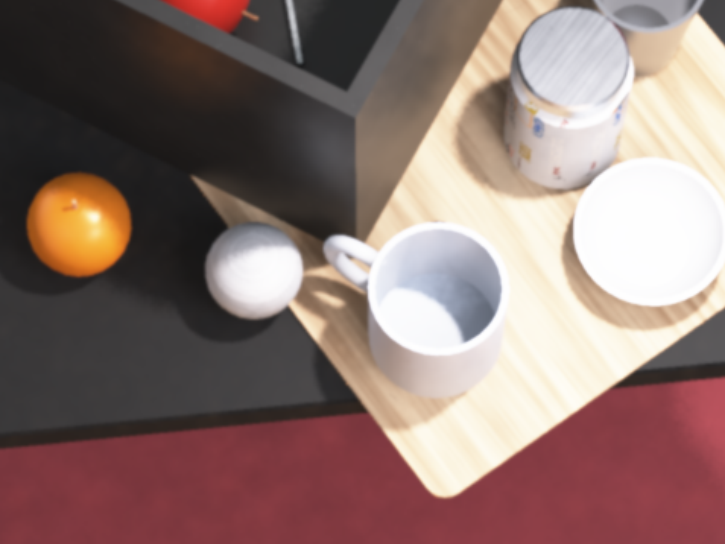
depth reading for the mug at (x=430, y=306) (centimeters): 206
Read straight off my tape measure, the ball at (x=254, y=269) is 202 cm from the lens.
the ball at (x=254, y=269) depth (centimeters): 202
